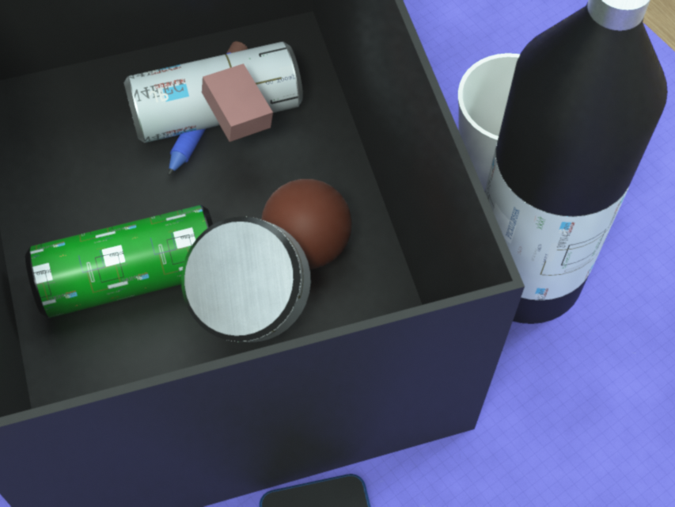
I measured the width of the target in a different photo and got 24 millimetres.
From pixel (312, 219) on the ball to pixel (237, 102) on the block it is 112 millimetres.
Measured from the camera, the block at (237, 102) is 823 millimetres away.
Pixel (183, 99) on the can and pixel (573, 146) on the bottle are 346 millimetres apart.
